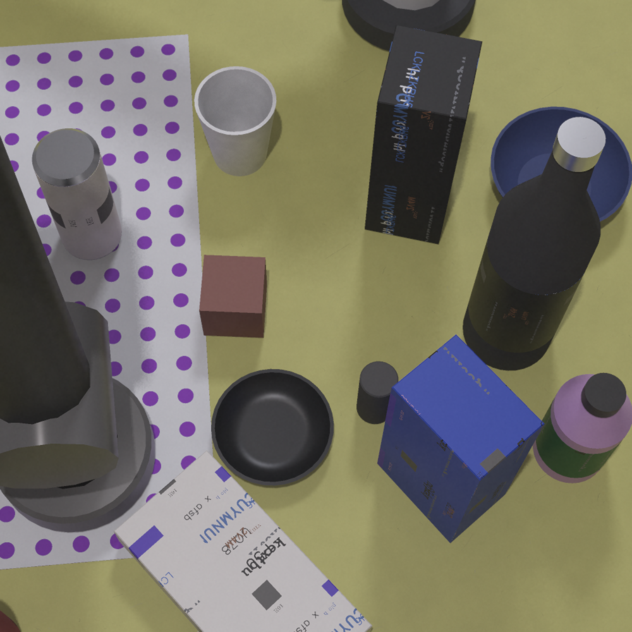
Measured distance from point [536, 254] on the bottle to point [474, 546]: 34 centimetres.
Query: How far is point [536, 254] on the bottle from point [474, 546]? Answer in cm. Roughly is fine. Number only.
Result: 34
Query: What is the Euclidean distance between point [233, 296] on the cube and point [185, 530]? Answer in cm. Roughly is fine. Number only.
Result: 26
